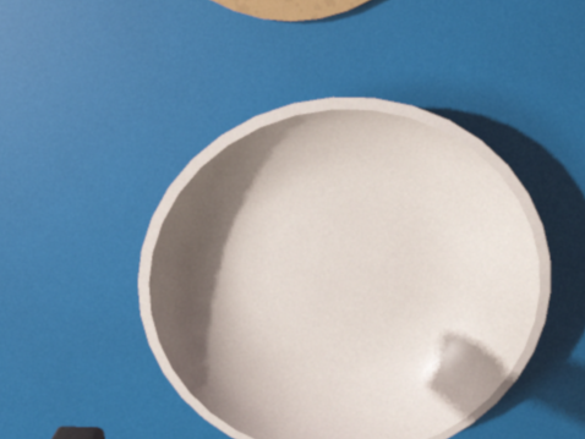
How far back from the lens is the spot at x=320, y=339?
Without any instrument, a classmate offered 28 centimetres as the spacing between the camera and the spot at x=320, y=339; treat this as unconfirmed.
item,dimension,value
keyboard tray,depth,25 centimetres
21.9 centimetres
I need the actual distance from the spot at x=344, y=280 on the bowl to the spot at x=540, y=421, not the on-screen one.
9.1 centimetres
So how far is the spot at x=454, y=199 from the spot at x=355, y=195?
2.9 centimetres
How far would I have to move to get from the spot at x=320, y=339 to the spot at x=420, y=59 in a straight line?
9.4 centimetres
